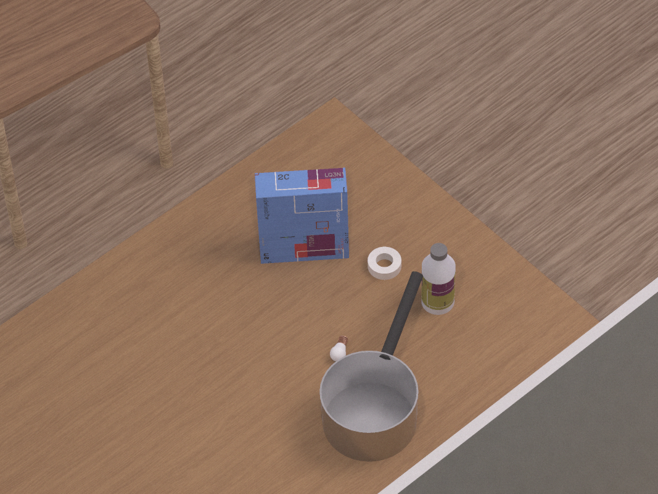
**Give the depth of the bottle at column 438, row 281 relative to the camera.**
Approx. 4.35 m.

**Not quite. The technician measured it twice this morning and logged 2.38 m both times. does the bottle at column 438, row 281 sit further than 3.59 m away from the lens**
No.

